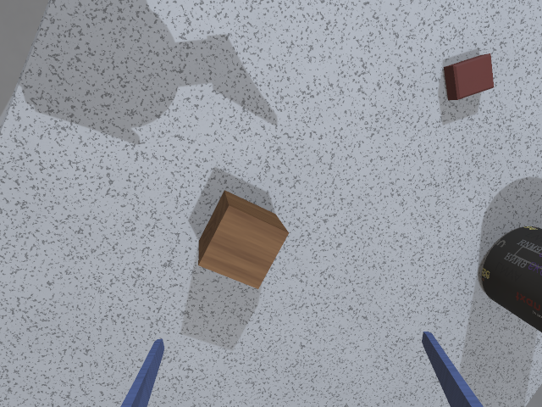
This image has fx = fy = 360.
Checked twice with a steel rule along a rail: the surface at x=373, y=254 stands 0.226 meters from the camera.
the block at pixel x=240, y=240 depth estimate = 0.171 meters
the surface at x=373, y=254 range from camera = 0.226 meters
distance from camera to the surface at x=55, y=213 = 0.184 meters
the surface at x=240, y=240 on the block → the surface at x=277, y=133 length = 0.063 meters
